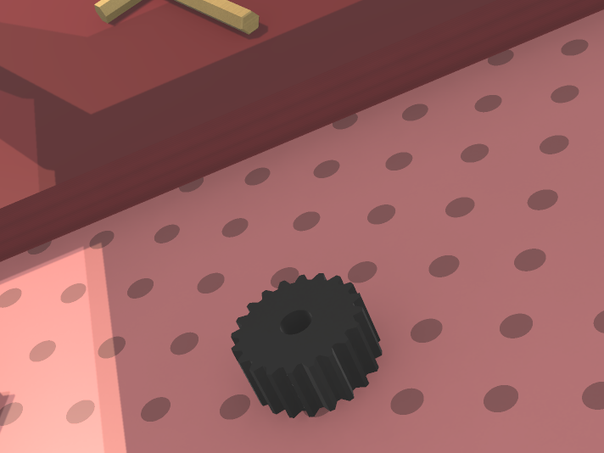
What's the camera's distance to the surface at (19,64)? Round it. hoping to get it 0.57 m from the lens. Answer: ~0.47 m
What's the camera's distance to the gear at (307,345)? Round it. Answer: ~0.31 m
